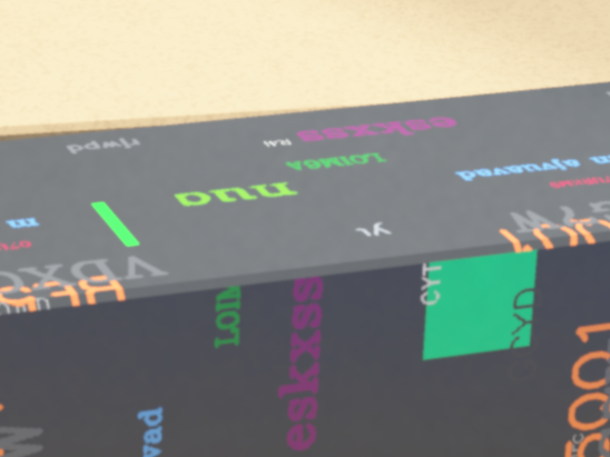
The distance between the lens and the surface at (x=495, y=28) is 35 cm.
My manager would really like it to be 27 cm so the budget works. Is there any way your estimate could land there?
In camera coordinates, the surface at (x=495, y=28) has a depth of 35 cm.
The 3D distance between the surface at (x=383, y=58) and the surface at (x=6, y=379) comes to 10 cm.
